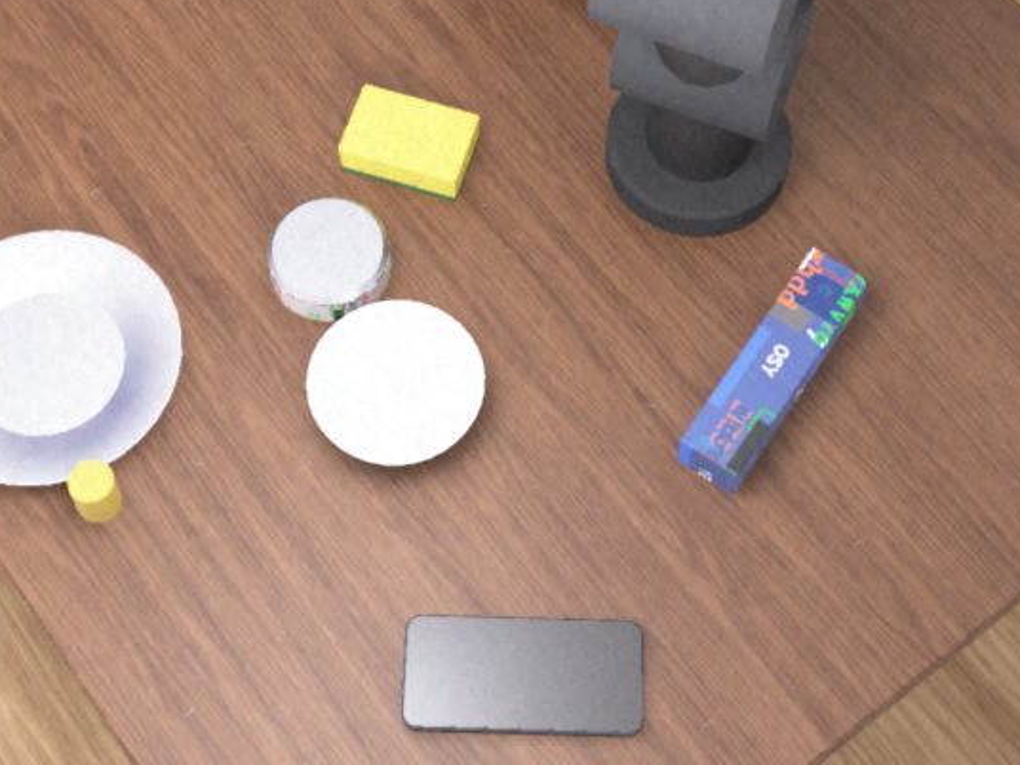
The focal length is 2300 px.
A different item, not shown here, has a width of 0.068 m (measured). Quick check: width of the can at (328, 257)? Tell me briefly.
Somewhere near 0.08 m.
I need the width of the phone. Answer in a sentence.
I'd say 0.07 m.
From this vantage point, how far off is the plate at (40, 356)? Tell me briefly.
Roughly 1.59 m.
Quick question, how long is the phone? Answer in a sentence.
My estimate is 0.15 m.
